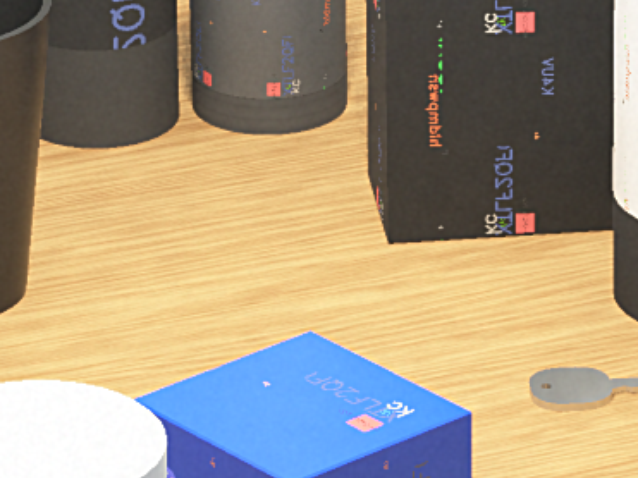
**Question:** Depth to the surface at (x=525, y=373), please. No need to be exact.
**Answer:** roughly 2.1 meters

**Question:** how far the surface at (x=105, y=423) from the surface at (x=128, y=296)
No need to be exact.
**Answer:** roughly 0.3 meters

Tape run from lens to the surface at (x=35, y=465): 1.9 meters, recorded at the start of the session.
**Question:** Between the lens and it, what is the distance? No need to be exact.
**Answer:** 1.9 meters

